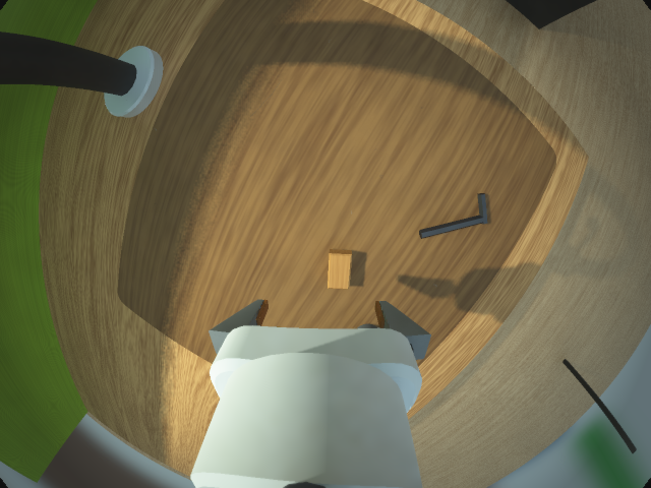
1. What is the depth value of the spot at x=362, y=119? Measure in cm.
Roughly 21 cm.
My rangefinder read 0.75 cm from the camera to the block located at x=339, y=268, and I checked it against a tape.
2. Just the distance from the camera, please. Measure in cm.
That 0.75 cm doesn't fit this picture. I'd estimate 24 cm.
